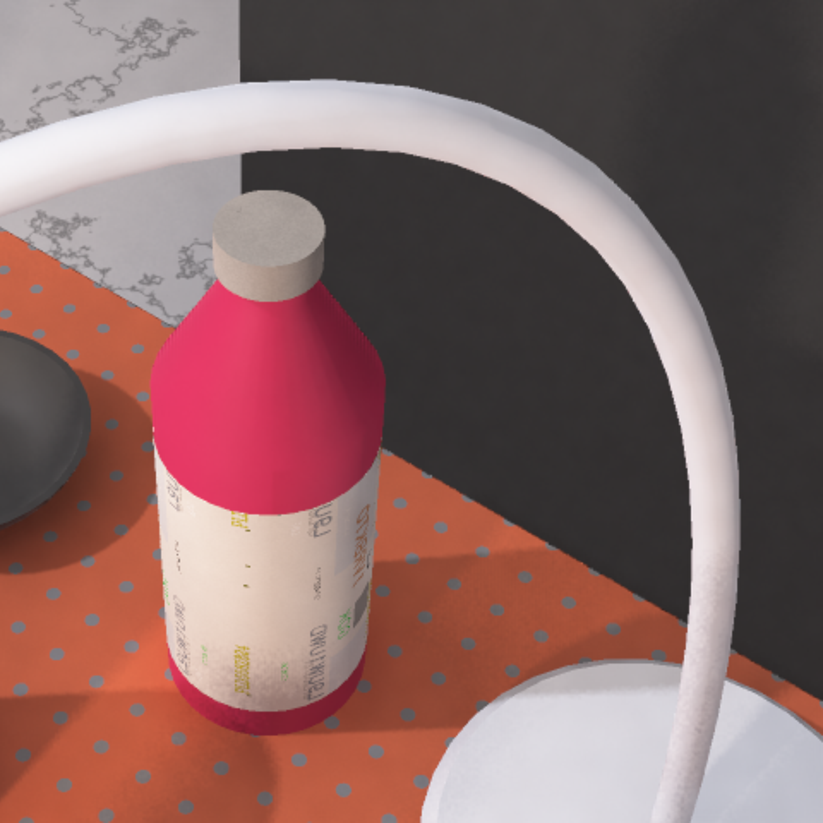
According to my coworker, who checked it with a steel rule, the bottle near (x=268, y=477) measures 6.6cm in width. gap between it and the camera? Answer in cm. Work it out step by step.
Real size ≈ 6.6 cm (from the question)
Endpoints: (155, 462), (379, 462)
Size in pixels = 379 - 155 = 224 px
Focal length ≈ 1840 px
Distance = focal length × real size / size in pixels = 1840 × 6.6 / 224 = 54.2 cm
